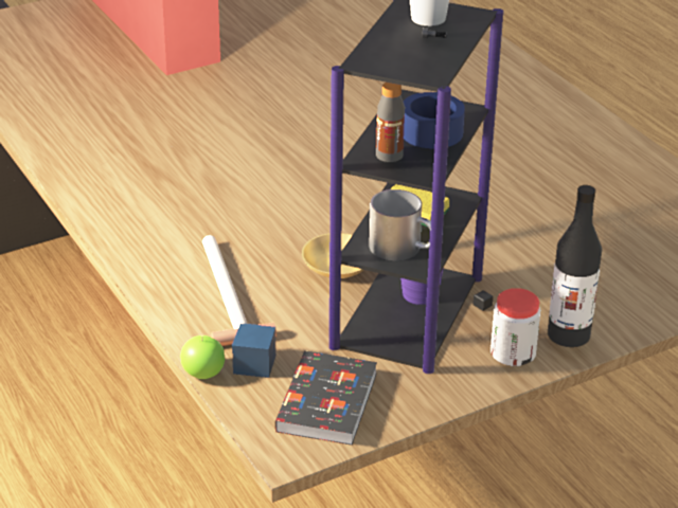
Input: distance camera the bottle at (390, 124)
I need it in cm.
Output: 240
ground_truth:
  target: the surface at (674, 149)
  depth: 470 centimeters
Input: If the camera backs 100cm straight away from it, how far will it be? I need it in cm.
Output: 570
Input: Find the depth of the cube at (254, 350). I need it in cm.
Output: 254
